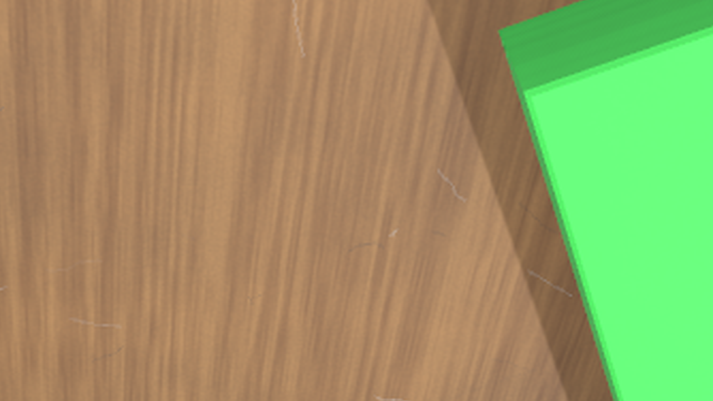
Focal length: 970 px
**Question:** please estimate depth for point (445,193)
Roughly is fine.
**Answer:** 17cm.

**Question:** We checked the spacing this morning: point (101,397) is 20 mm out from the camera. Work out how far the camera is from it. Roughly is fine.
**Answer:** 20 mm can't be right. It looks like about 20cm.

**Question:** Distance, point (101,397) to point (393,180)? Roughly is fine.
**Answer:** 8cm.

